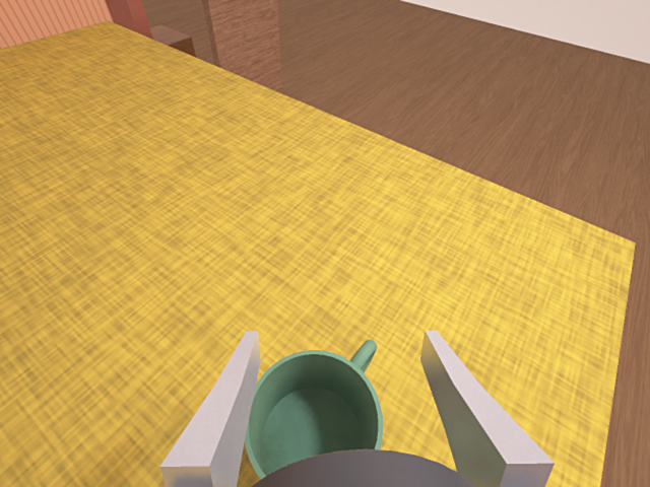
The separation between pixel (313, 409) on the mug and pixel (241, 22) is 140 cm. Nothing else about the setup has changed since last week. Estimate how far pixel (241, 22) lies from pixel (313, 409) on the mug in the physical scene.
140 cm
